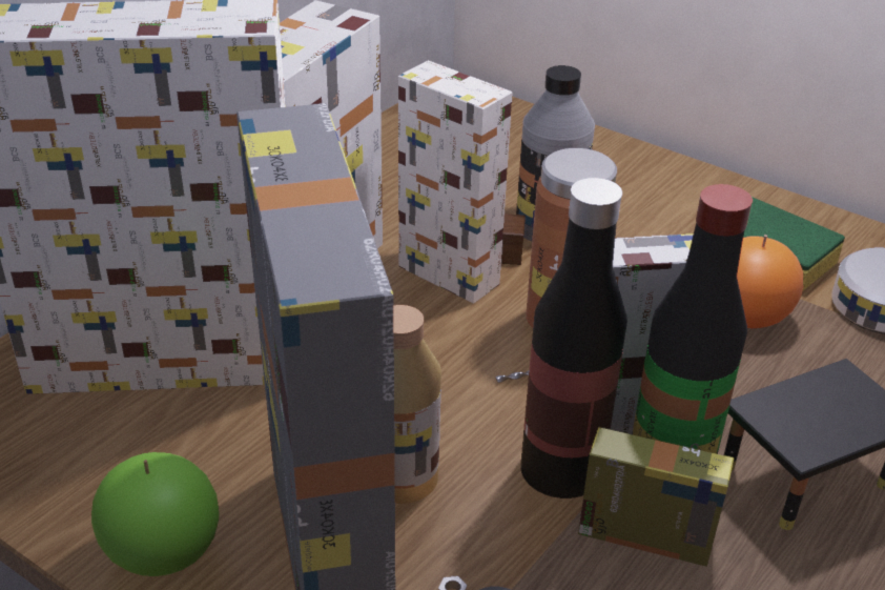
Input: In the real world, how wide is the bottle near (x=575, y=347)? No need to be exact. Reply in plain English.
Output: Around 6 centimetres, I'd say.
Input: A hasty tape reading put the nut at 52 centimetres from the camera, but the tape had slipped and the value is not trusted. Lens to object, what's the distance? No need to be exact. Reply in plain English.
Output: About 76 centimetres.
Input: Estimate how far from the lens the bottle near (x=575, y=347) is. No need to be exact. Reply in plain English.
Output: Roughly 73 centimetres.
